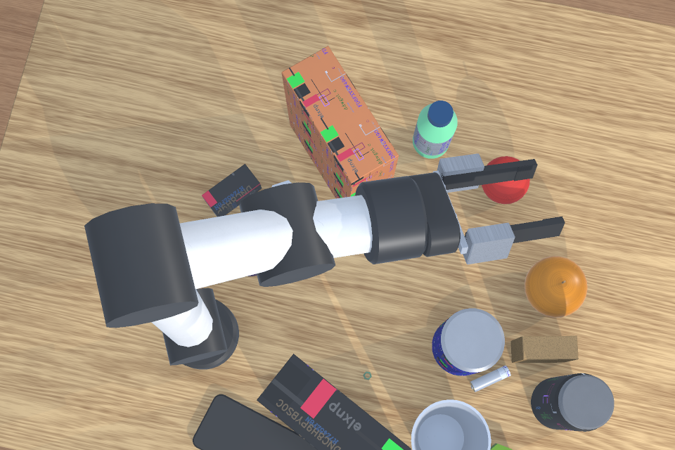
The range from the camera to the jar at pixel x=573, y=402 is 38.9 inches.
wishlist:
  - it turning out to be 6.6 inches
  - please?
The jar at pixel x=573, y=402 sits 38.9 inches from the camera.
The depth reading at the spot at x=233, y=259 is 27.6 inches.
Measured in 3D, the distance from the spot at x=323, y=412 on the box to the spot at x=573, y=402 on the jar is 10.9 inches.
